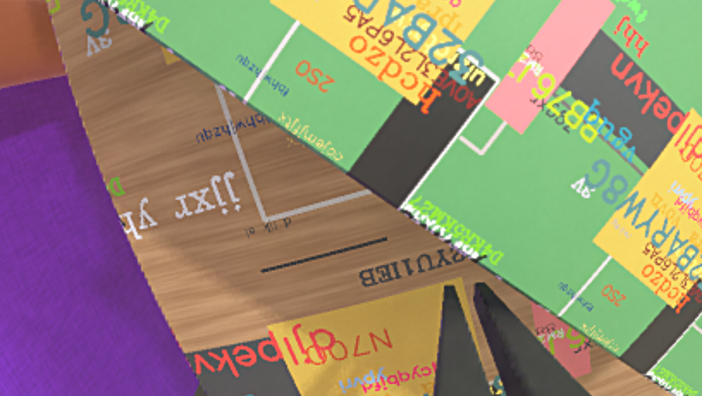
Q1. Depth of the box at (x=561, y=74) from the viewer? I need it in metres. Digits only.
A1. 0.07

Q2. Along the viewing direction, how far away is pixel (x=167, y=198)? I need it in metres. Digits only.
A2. 0.167

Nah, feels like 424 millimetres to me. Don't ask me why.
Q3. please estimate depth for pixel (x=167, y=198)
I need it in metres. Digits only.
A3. 0.167

